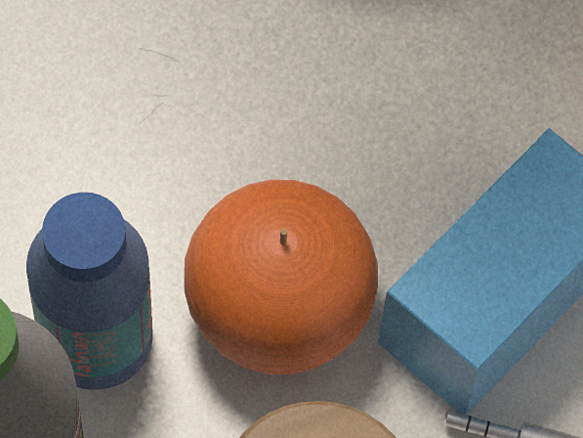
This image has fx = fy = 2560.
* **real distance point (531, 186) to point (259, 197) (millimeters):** 106
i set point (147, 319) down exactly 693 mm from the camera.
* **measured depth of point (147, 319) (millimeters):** 693
